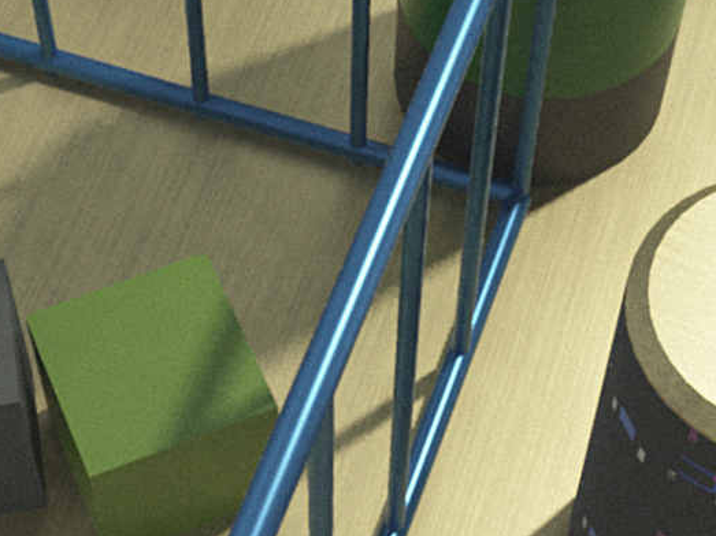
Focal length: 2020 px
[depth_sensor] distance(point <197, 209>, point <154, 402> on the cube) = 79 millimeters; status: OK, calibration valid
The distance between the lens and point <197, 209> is 451 millimeters.
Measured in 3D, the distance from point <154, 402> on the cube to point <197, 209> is 79 millimeters.
